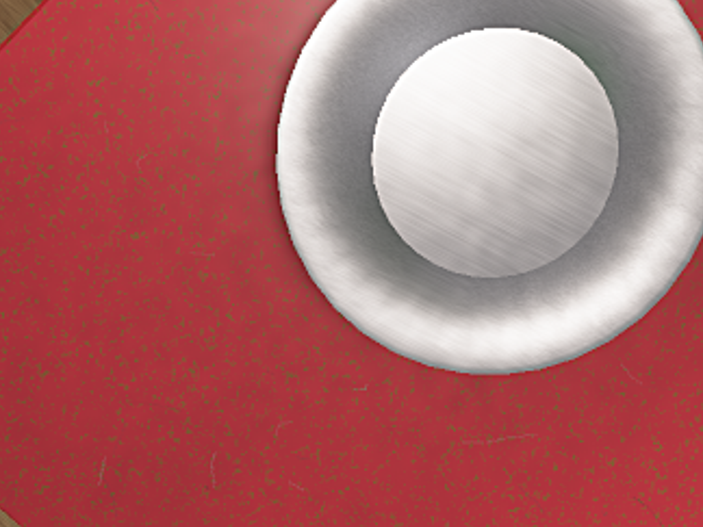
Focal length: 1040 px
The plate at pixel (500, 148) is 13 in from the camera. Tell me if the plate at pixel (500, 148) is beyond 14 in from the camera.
No

